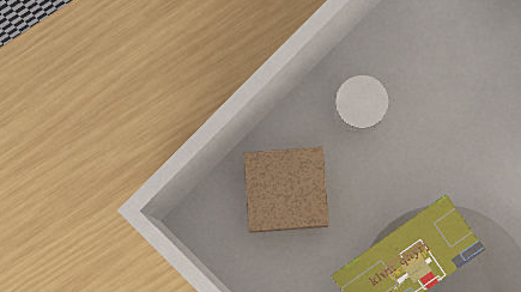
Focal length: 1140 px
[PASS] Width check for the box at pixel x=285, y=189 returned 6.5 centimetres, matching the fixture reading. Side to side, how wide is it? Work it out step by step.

Actual span ~ 6.5 cm (from the question)
There's nothing to calculate: the width is 6.5 cm.
